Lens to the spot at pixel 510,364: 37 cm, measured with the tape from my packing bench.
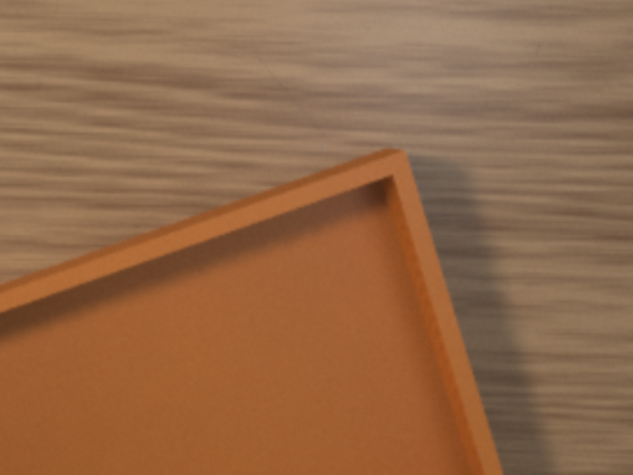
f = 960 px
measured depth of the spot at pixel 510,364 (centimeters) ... 37
